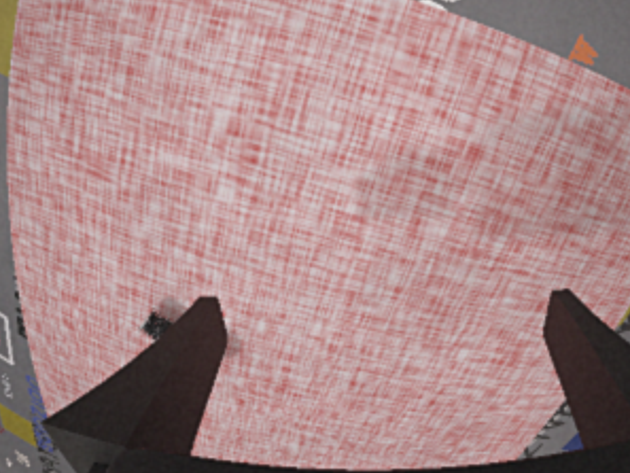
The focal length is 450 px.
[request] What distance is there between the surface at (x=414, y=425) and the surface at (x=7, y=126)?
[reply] 0.302 meters.
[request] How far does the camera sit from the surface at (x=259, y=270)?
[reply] 0.222 meters.
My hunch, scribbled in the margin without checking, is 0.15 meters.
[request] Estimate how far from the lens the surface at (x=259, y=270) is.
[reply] 0.222 meters.
